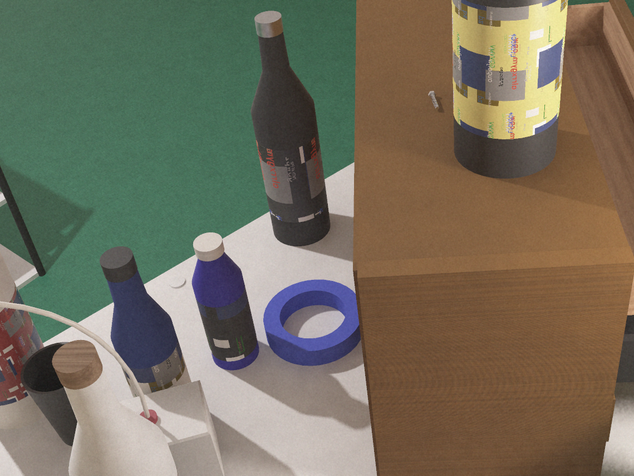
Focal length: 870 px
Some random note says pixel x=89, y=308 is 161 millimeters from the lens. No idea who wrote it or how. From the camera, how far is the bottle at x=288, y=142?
1013 millimeters
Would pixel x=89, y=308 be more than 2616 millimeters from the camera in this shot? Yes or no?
no
